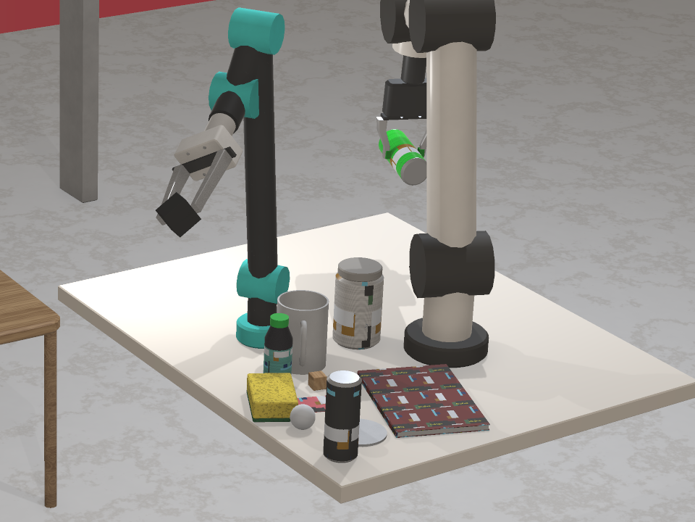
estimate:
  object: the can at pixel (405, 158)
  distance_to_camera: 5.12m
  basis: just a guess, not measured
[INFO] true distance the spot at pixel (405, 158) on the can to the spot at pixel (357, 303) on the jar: 0.34m
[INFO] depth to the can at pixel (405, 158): 4.07m
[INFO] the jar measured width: 0.08m
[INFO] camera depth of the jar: 3.87m
